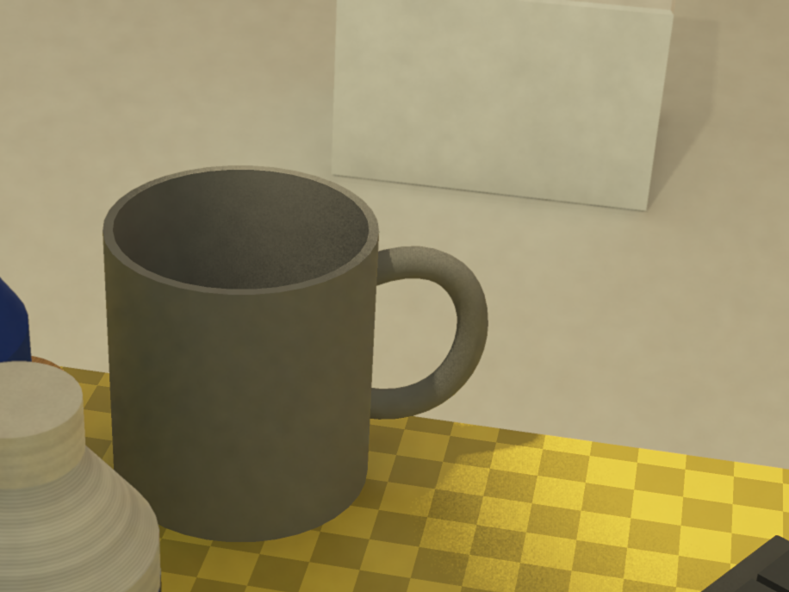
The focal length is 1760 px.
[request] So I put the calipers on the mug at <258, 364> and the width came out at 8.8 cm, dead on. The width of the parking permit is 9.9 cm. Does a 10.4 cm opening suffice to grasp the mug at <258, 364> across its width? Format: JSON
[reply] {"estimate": true}
